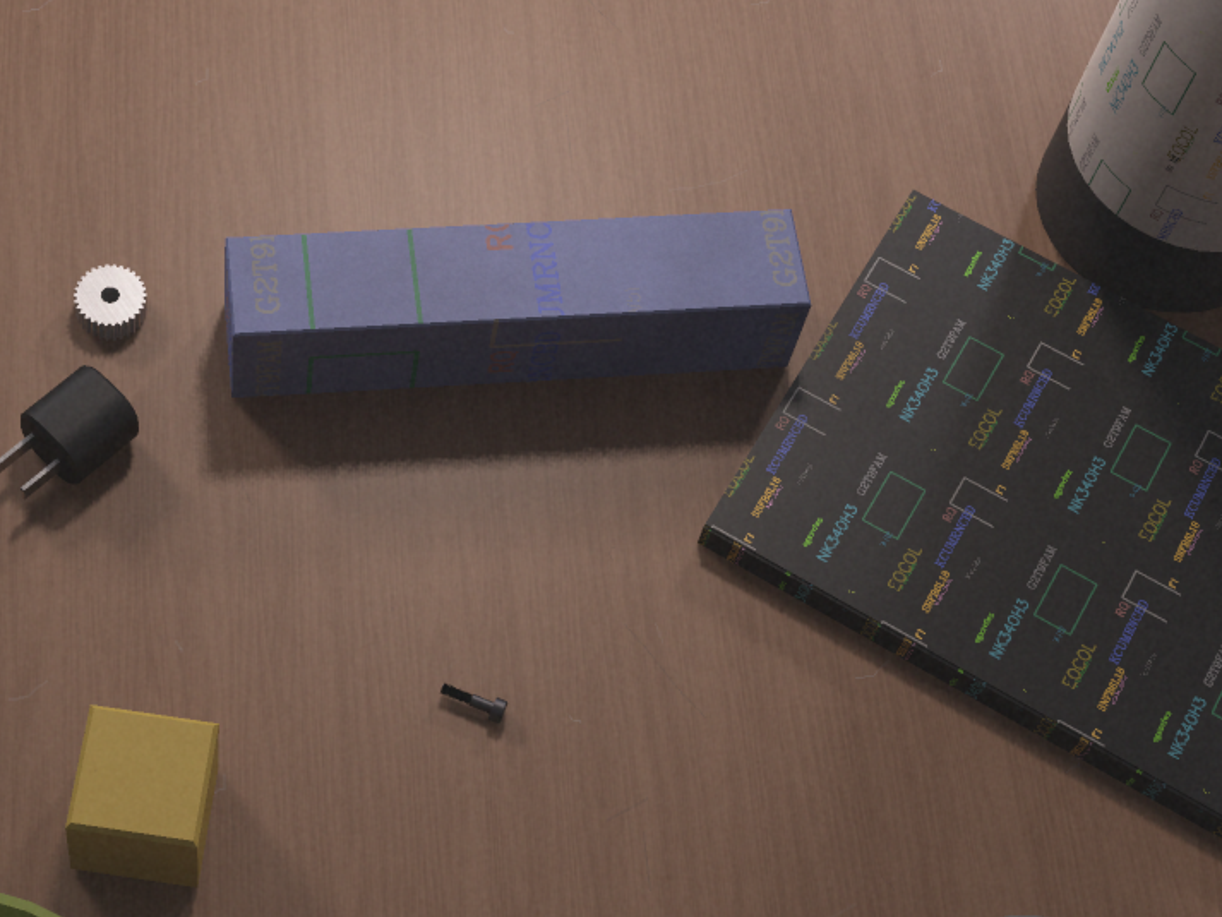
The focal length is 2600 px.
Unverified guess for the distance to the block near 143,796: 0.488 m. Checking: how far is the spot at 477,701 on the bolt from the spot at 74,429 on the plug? roughly 0.155 m
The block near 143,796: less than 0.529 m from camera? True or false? false
